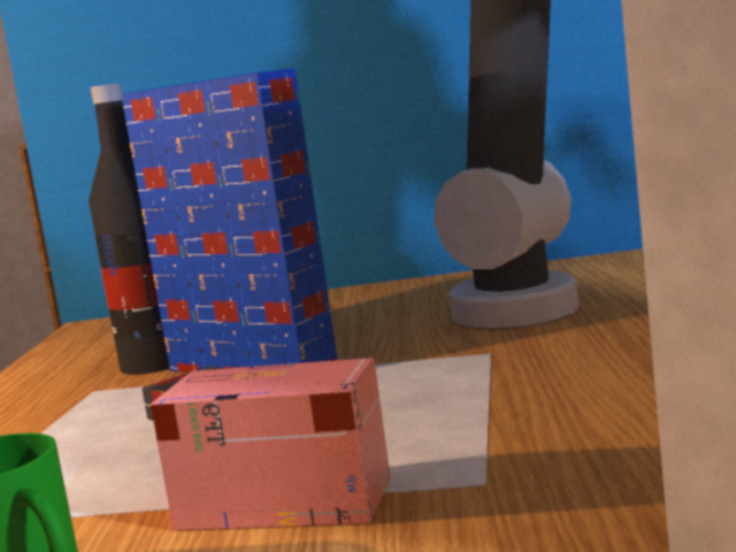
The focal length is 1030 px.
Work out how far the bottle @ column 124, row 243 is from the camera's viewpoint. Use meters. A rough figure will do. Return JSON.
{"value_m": 1.06}
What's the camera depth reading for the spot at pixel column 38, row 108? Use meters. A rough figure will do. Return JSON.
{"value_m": 1.38}
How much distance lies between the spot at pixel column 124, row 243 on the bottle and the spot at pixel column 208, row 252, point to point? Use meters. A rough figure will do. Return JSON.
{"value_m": 0.11}
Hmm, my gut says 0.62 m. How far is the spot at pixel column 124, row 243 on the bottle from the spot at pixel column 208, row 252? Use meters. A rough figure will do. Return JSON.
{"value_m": 0.11}
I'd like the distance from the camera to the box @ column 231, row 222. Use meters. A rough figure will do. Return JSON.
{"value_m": 0.98}
